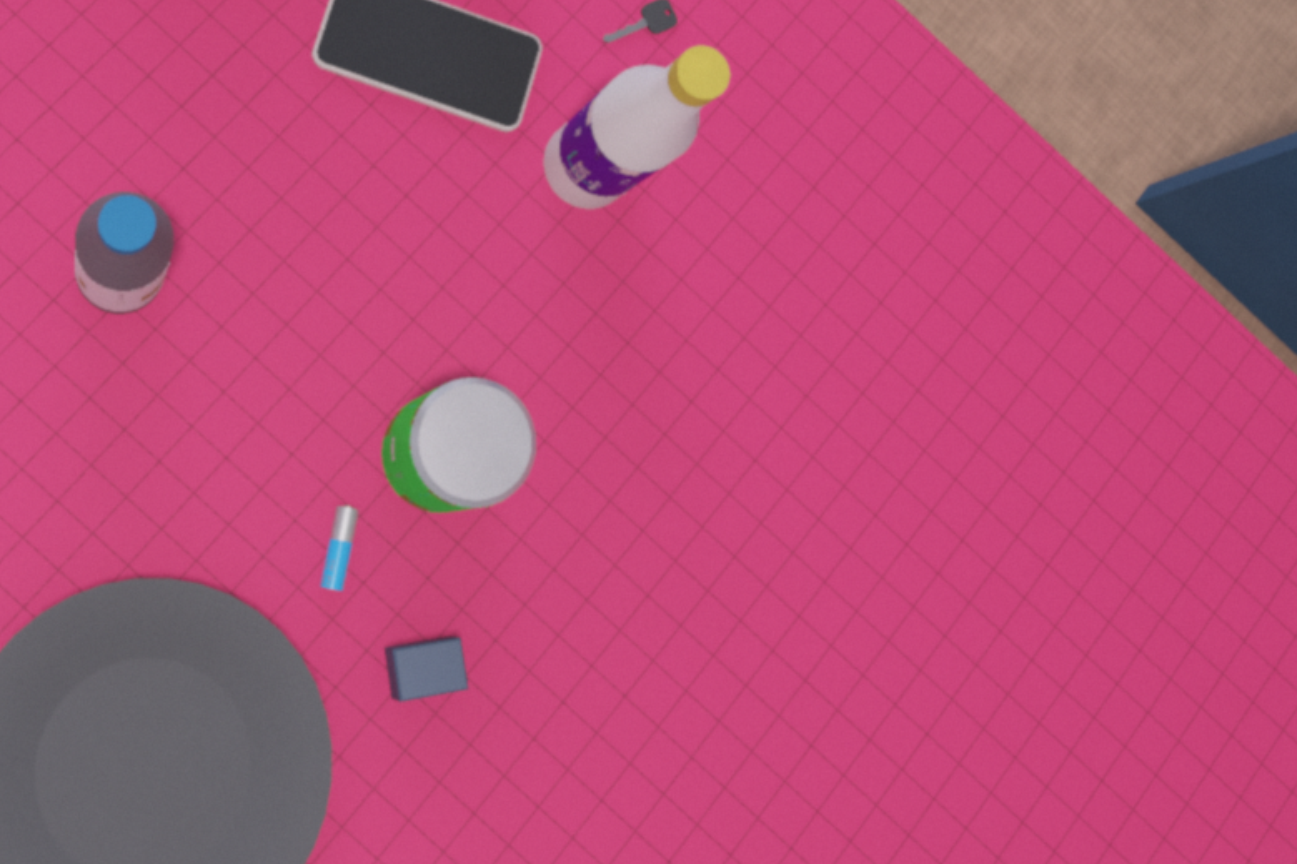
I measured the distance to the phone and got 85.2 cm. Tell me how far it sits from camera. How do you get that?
Distance from the camera ≈ 85.2 cm (your figure)
No estimate is needed, so the answer is 85.2 cm.
